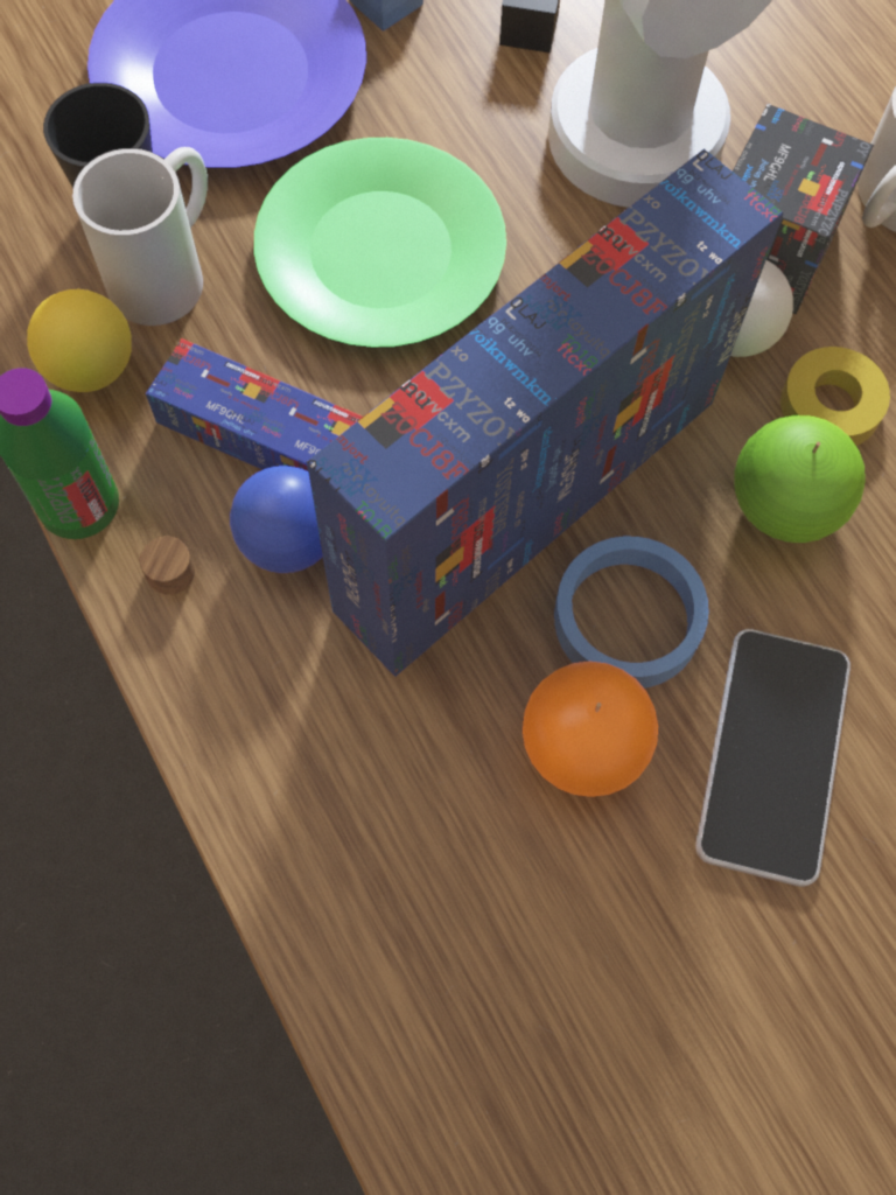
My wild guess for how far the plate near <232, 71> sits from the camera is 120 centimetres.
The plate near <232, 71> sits 103.4 centimetres from the camera.
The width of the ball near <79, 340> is 6.5 centimetres.
